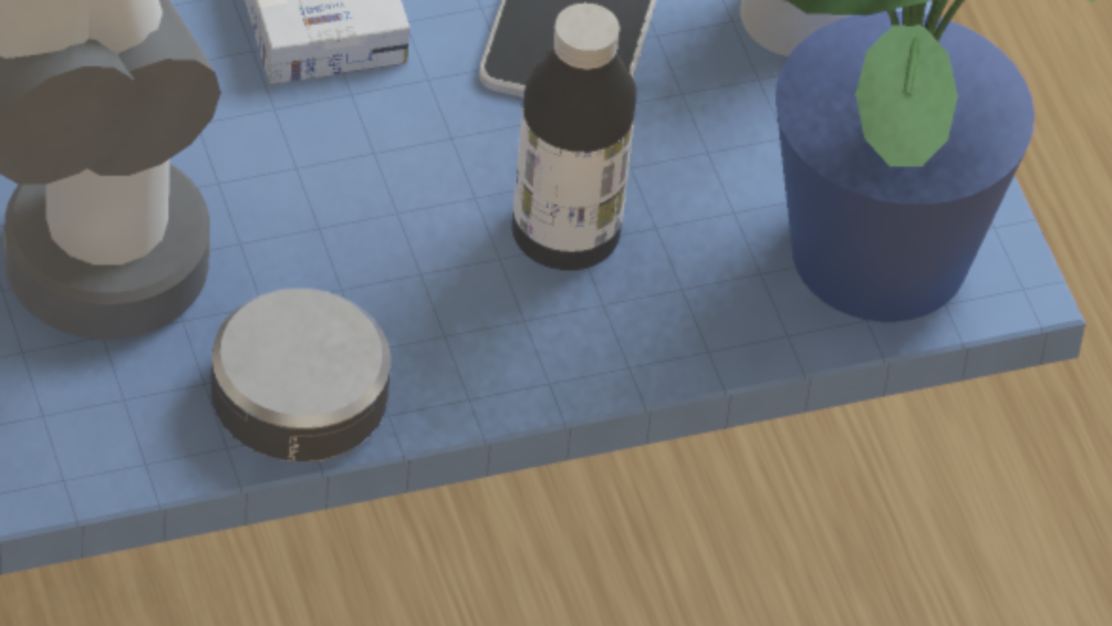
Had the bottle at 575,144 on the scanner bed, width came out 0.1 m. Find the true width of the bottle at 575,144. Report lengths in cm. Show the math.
Actual size = 10.0 cm (from the question)
No estimate is needed, so the answer is 10.0 cm.
